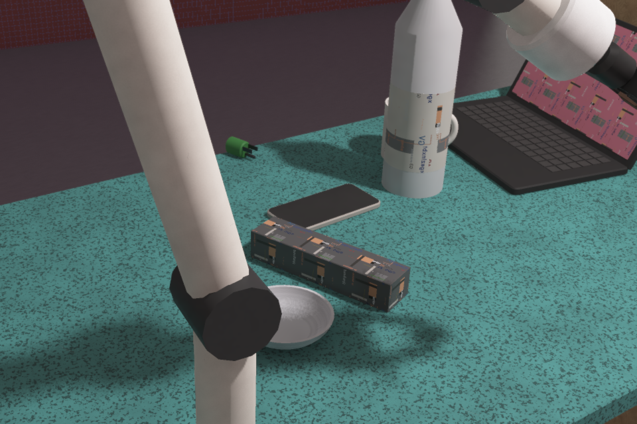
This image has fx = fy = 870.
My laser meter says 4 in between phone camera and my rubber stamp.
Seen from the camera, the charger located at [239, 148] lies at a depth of 51 in.
